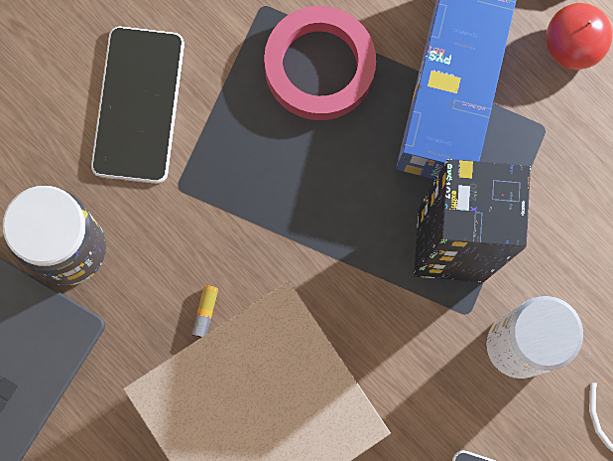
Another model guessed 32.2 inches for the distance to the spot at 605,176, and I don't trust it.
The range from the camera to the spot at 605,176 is 45.3 inches.
